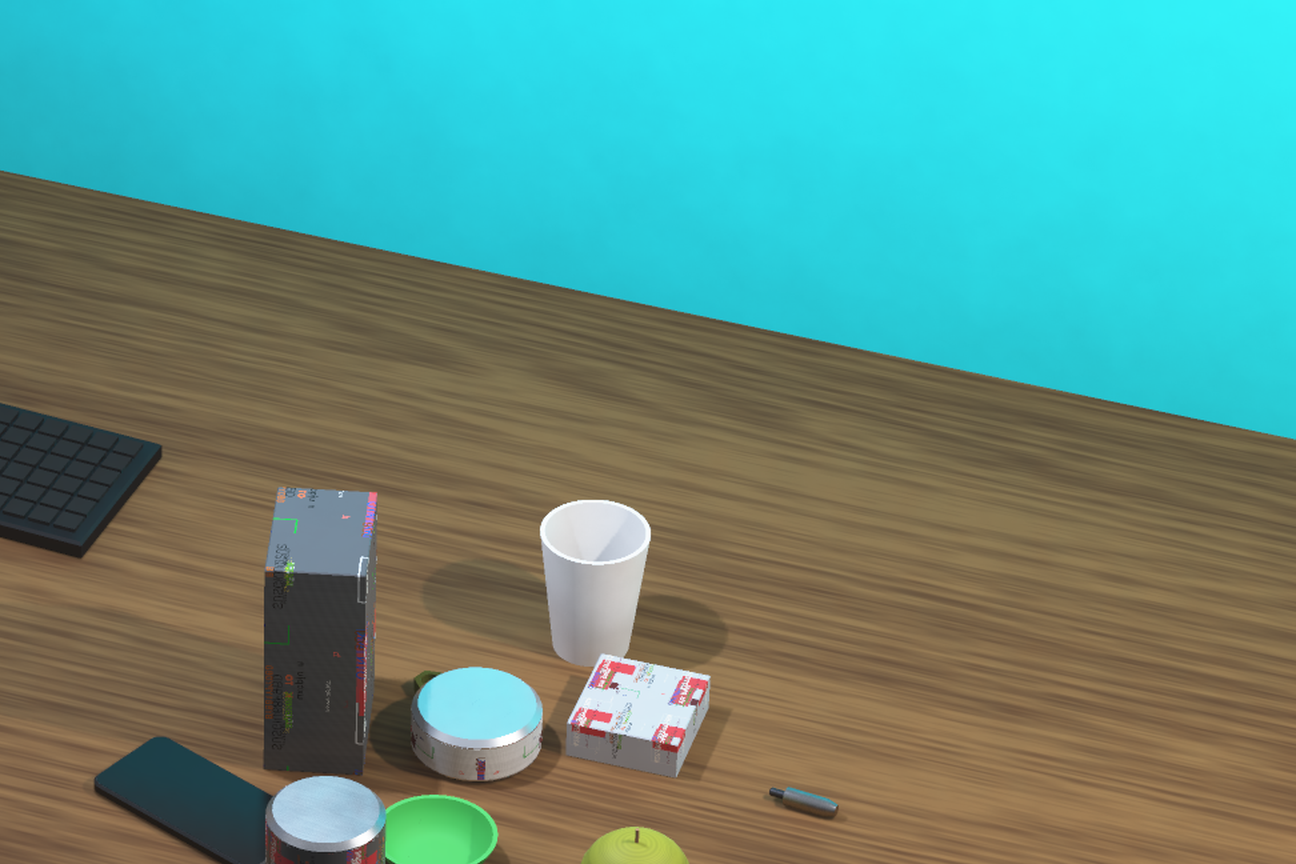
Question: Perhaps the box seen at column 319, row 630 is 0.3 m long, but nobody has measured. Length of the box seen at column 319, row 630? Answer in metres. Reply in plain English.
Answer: 0.2 m, roughly.

